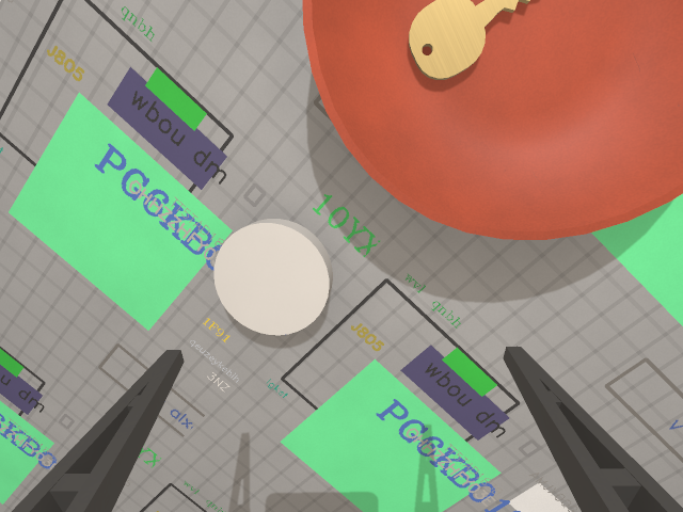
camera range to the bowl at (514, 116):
142 mm
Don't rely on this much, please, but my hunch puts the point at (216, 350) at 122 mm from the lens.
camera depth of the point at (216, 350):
191 mm
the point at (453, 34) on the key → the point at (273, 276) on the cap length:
118 mm
